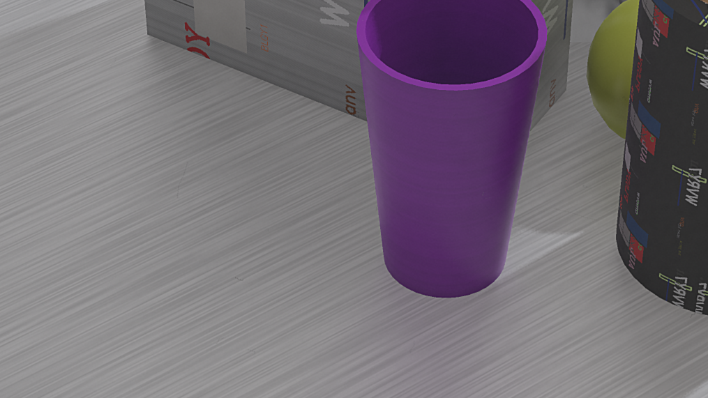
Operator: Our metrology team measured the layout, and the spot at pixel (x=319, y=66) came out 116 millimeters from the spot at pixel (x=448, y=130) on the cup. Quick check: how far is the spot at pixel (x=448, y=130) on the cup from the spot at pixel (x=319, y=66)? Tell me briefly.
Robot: Straight line: 116 millimeters.
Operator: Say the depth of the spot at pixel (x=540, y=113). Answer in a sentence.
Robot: The camera is 721 millimeters from the spot at pixel (x=540, y=113).
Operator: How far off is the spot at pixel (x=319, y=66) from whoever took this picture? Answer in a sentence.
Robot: The depth is 719 millimeters.
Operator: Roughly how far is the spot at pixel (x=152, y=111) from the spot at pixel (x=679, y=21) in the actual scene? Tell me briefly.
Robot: 203 millimeters
